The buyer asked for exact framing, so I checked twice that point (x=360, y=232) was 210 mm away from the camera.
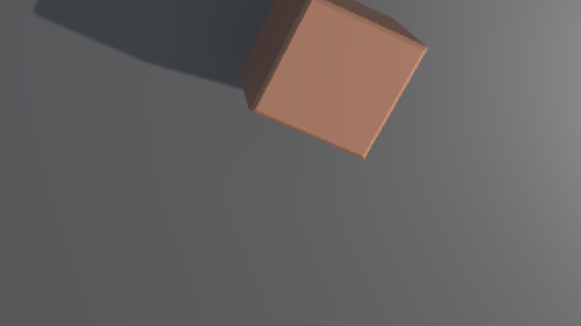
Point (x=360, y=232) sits 210 mm from the camera.
